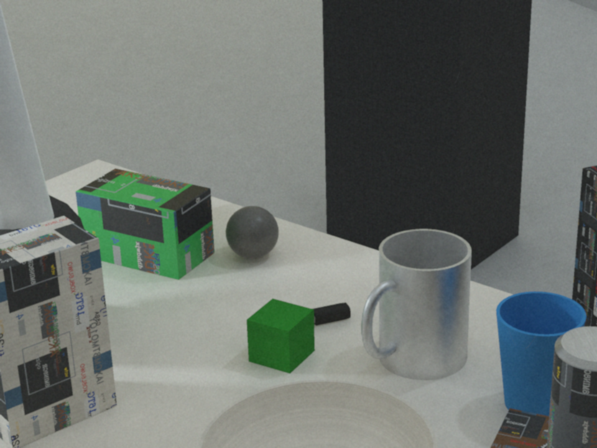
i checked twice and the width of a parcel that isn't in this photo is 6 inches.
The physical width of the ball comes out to 2 inches.
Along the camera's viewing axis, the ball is 50 inches out.
